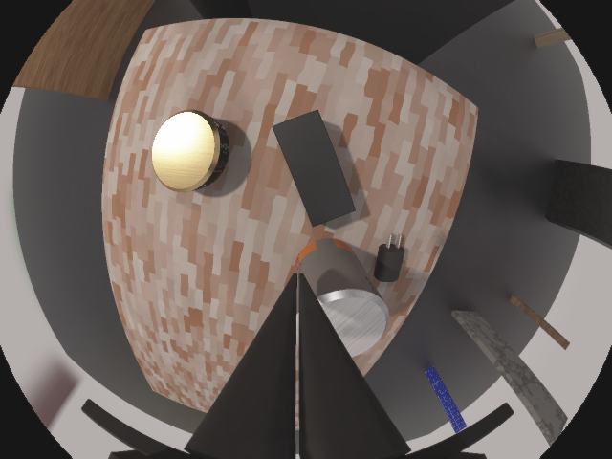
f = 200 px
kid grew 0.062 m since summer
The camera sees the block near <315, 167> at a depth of 0.175 m.
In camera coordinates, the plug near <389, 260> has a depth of 0.211 m.
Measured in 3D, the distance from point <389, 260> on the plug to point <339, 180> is 0.105 m.
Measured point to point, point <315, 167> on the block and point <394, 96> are 0.134 m apart.
